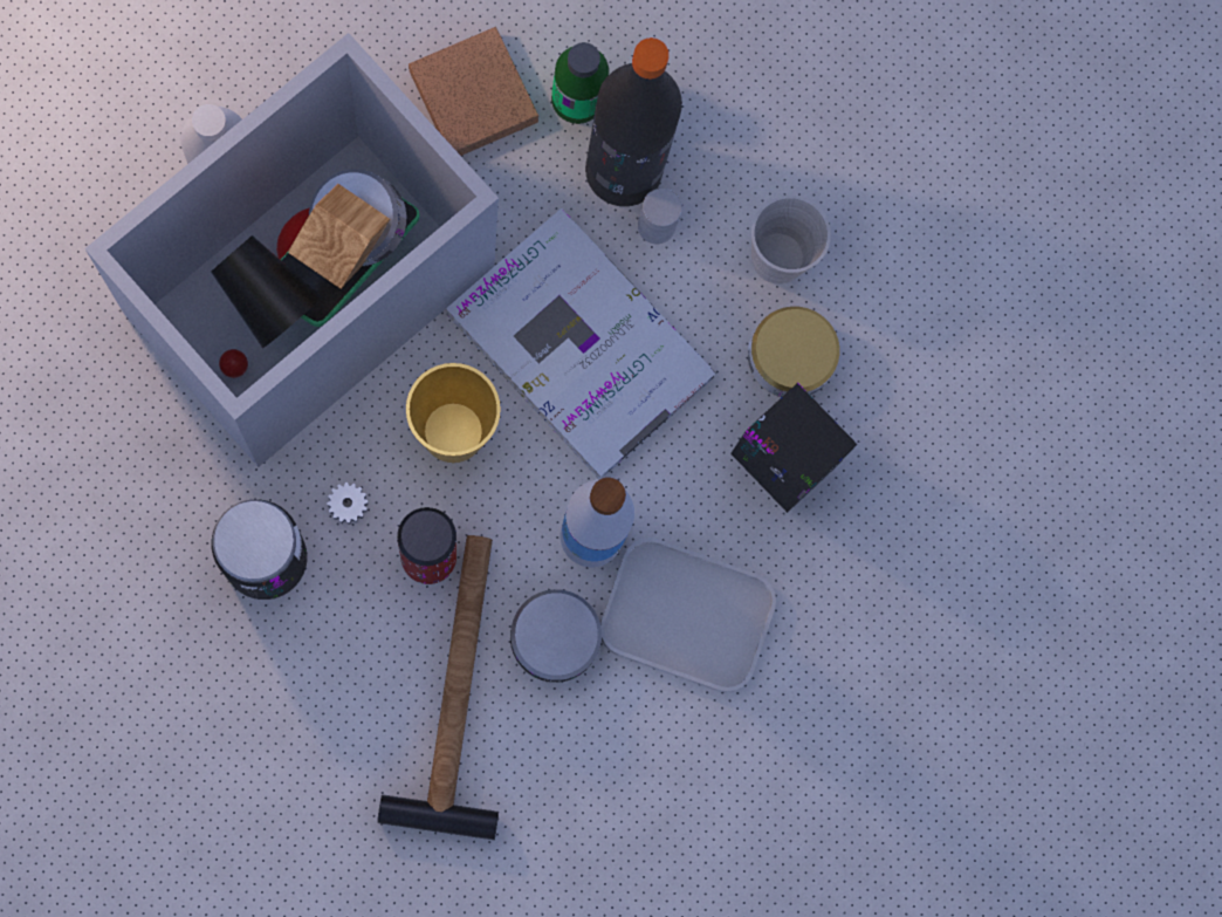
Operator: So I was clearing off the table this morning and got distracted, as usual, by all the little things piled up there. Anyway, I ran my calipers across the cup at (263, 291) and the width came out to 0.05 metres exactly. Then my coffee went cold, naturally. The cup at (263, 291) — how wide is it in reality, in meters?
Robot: 0.05 metres wide.
